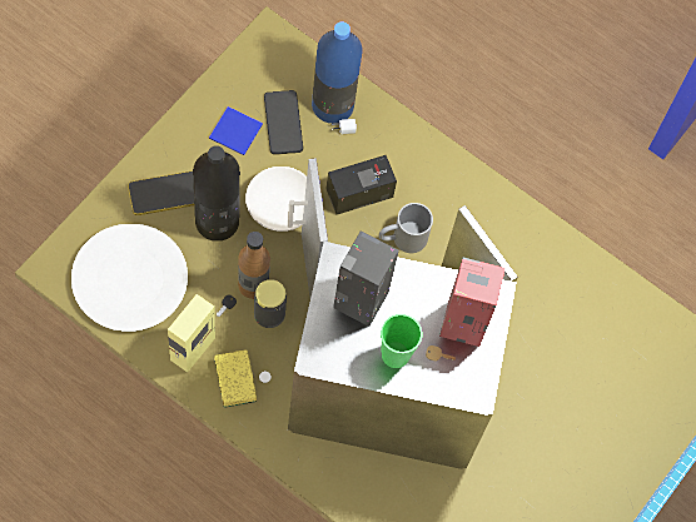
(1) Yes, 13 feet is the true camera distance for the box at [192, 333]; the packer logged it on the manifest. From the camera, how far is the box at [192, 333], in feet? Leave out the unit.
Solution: 13
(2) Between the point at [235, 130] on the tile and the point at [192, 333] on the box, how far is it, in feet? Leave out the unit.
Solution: 2
